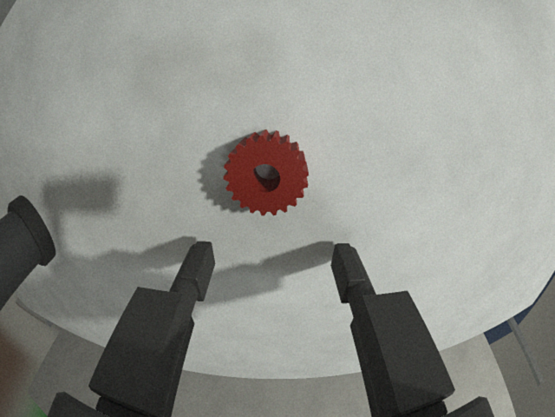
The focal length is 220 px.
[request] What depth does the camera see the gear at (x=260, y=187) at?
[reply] Somewhere near 10.2 cm.
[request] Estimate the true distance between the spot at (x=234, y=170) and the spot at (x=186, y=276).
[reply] Around 5.3 cm.
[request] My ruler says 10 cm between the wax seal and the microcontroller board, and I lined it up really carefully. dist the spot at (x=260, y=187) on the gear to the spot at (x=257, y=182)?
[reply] ~0.3 cm
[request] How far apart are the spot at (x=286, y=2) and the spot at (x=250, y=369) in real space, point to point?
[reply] It's about 35.7 cm.
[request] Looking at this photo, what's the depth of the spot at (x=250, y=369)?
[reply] Depth: 24.6 cm.
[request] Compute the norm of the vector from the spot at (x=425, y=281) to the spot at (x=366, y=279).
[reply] That's roughly 9.4 cm.
